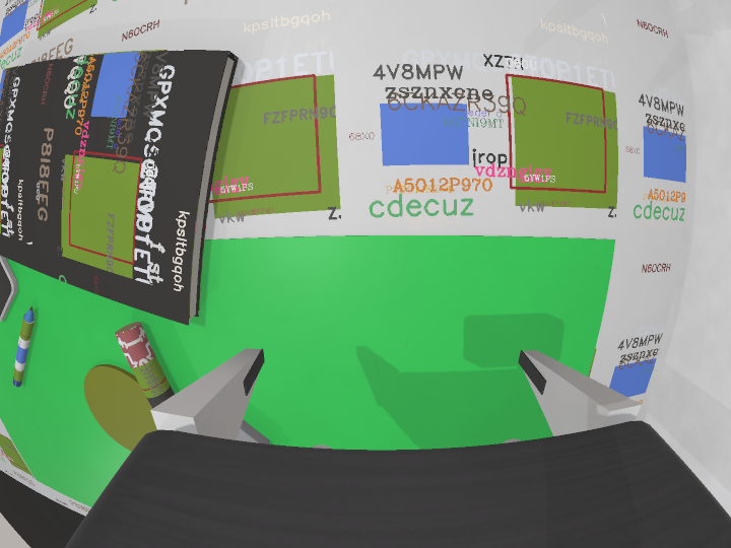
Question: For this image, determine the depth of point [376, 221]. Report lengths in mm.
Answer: 190mm.

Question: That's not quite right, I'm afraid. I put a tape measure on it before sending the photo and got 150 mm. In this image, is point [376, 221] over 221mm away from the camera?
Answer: No.

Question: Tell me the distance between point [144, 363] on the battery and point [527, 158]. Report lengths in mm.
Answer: 215mm.

